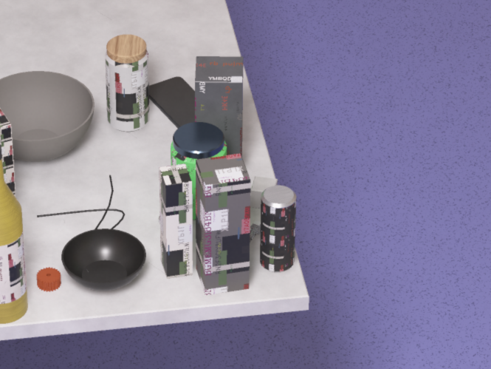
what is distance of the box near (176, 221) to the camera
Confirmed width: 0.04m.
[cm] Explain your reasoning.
True size = 4.0 cm (given)
Opposite edges: (160, 221), (191, 220)
Size in pixels = √((191 - 160)² + (221 - 220)²) = 31 px
Focal length ≈ 2320 px
Distance = focal length · true size / size in pixels = 2320 · 4.0 / 31 = 299.4 cm
